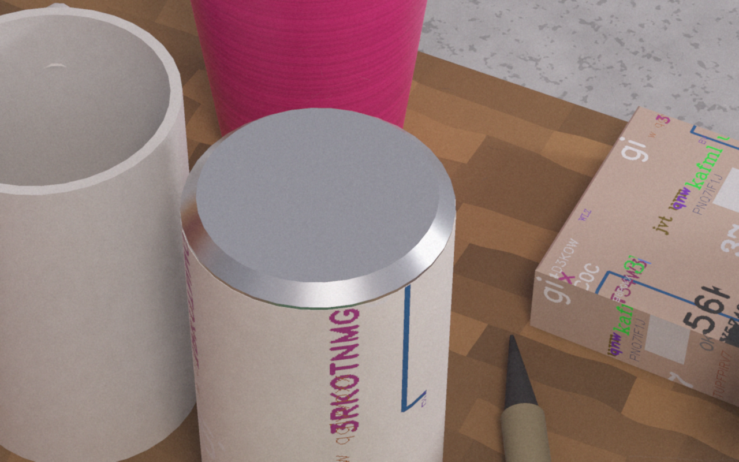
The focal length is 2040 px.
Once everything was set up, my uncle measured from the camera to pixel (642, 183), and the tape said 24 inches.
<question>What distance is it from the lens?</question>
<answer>24 inches</answer>
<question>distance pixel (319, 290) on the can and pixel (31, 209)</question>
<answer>3.2 inches</answer>
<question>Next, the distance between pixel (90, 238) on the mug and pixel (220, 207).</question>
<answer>1.9 inches</answer>
